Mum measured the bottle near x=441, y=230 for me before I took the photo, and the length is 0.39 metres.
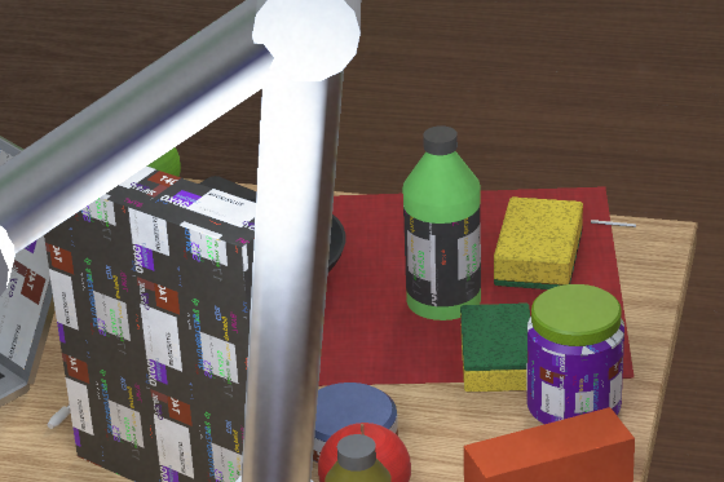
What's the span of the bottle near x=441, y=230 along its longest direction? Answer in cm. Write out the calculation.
Actual span ≈ 39.0 cm (as stated)
So the length is 39.0 cm.
